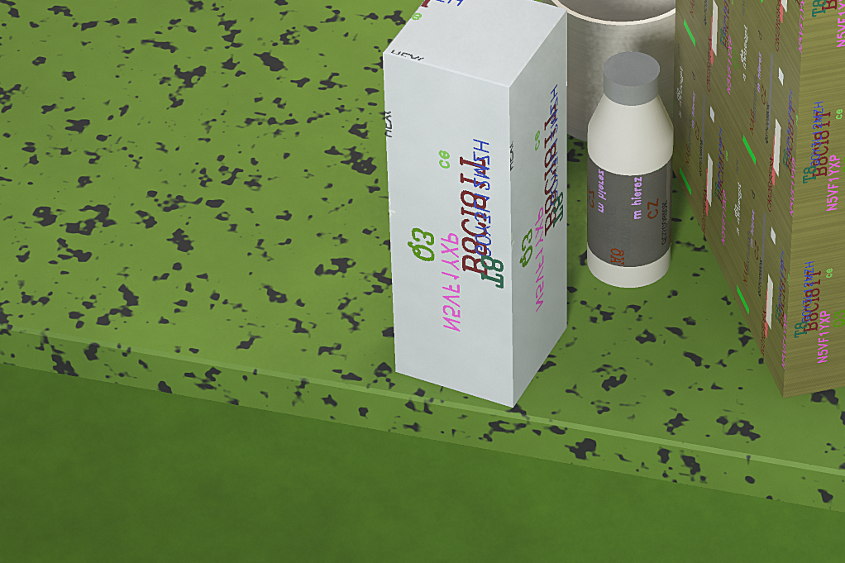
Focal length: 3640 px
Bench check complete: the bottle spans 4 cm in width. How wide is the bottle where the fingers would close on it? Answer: Edge to edge, the bottle spans 4 cm.
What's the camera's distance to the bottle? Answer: The range from the camera to the bottle is 170 cm.
